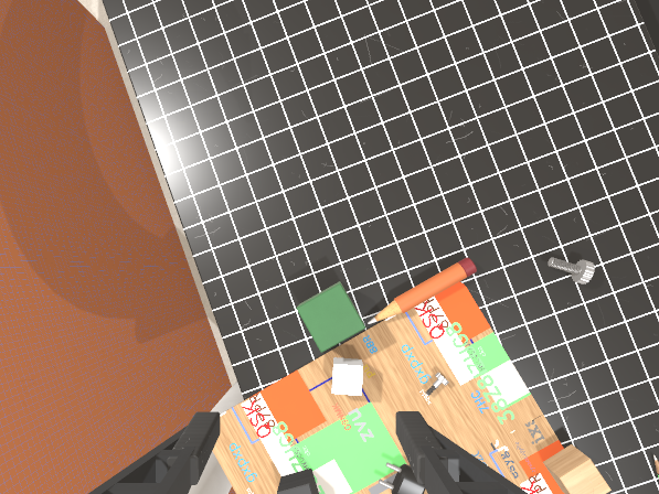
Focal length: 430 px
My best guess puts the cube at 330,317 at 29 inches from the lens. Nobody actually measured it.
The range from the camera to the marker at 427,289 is 17.5 inches.
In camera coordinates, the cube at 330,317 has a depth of 16.4 inches.
